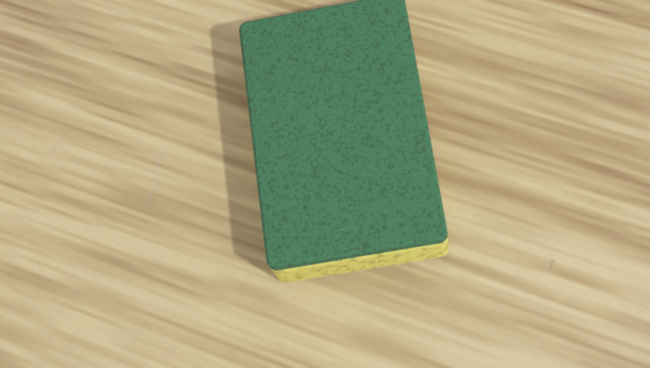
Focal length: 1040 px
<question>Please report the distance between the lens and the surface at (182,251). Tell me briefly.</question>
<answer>The surface at (182,251) is at a depth of 401 millimeters.</answer>
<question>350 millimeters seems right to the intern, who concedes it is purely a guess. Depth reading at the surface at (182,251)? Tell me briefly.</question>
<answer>The distance between the lens and the surface at (182,251) is 401 millimeters.</answer>
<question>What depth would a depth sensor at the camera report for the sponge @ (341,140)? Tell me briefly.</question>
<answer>The distance between the lens and the sponge @ (341,140) is 381 millimeters.</answer>
